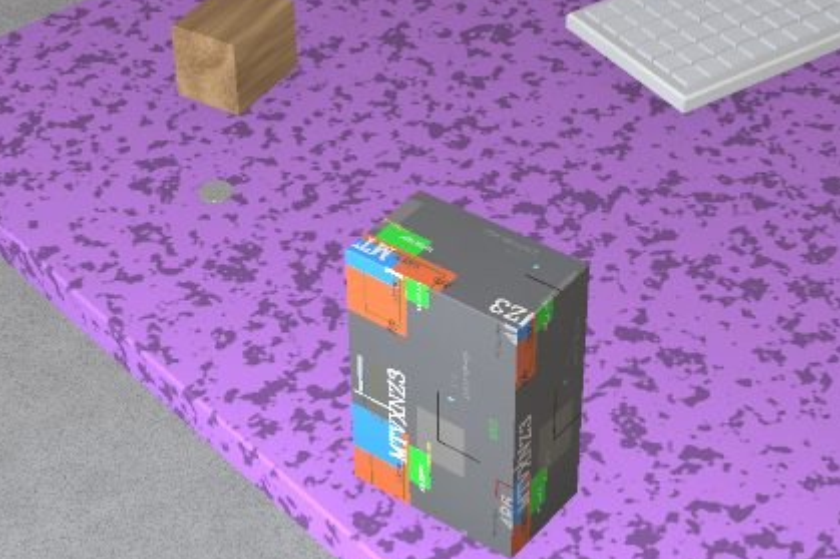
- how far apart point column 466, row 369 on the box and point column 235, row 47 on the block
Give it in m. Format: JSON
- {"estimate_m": 0.42}
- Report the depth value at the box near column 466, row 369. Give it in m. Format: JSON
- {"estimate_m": 1.01}
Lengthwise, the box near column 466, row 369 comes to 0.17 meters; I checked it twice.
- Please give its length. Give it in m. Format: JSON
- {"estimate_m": 0.17}
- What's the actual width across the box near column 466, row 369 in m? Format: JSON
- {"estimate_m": 0.12}
